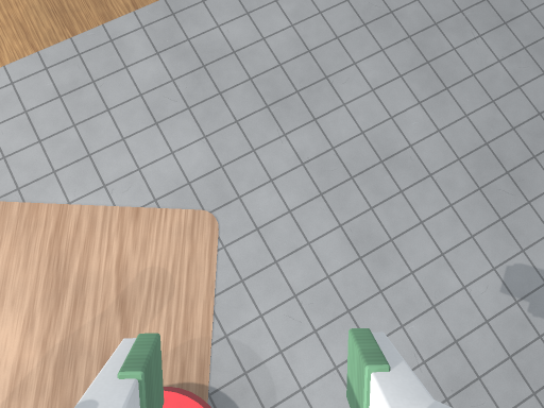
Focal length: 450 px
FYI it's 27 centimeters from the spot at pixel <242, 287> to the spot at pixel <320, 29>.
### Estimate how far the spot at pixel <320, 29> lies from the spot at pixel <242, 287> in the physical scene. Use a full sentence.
Taking depth into account, the spot at pixel <242, 287> and the spot at pixel <320, 29> are 27 centimeters apart.

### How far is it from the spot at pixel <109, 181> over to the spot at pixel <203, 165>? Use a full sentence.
The straight-line distance between the spot at pixel <109, 181> and the spot at pixel <203, 165> is 8.4 centimeters.

